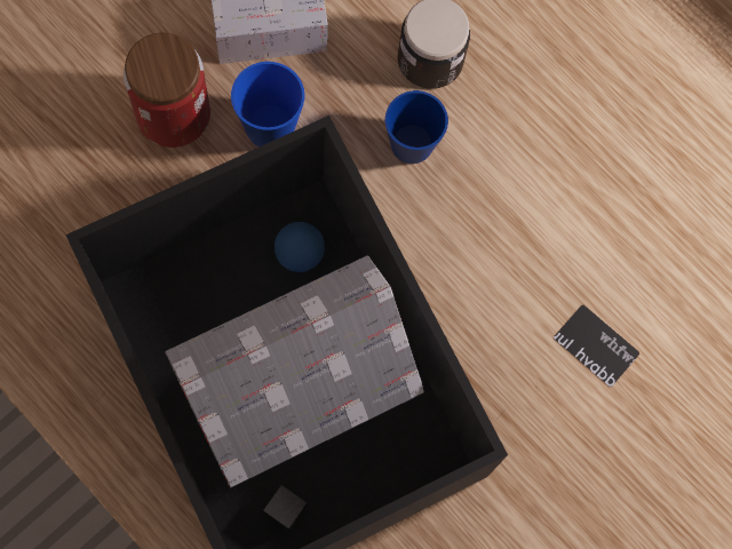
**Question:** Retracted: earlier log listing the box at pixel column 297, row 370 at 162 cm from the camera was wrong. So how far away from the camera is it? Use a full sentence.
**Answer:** The camera sees the box at pixel column 297, row 370 at a depth of 139 cm.

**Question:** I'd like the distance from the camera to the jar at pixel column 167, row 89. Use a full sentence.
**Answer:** The jar at pixel column 167, row 89 sits 155 cm from the camera.

